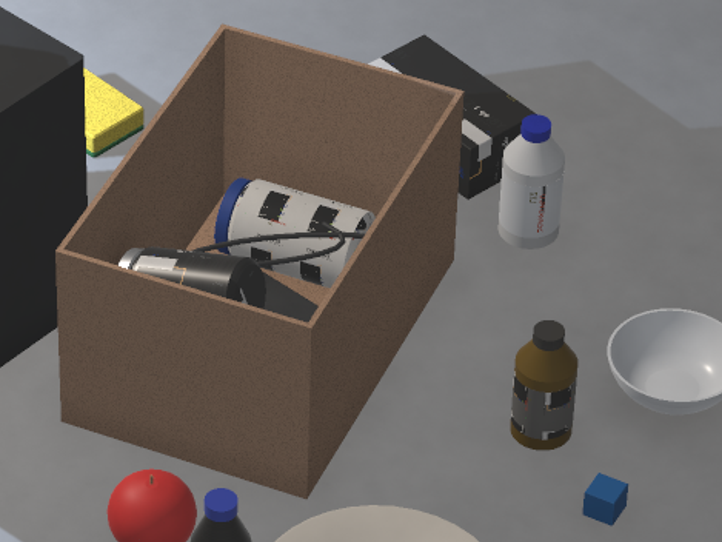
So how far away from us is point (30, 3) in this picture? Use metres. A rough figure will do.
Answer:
4.2
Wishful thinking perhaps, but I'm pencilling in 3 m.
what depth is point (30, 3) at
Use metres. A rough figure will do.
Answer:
4.2
